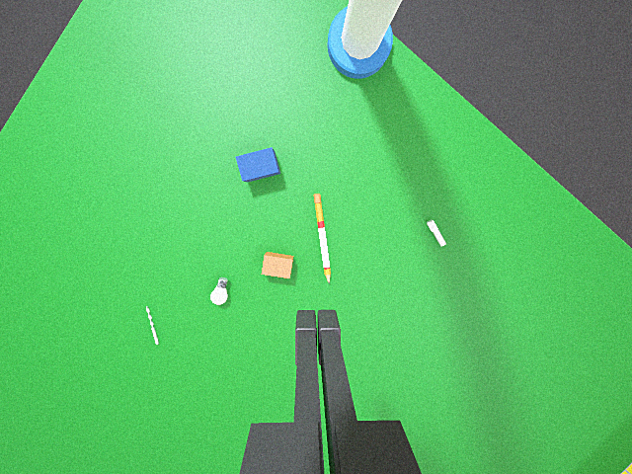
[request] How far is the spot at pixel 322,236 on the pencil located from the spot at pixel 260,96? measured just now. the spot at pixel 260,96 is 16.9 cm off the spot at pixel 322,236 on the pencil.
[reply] 16.9 cm
